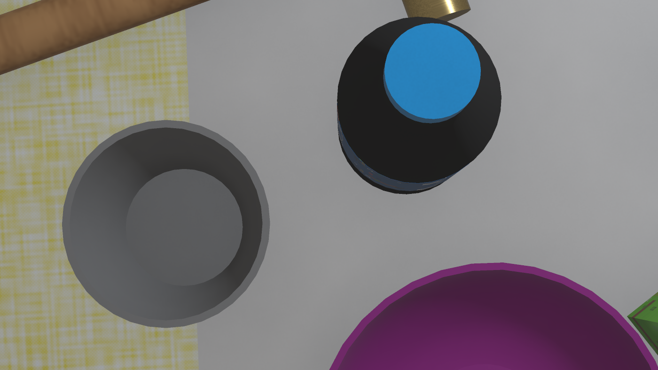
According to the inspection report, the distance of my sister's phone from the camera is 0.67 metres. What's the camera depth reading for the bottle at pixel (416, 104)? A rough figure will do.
0.54 metres.
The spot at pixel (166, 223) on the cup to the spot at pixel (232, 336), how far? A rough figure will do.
0.06 metres.
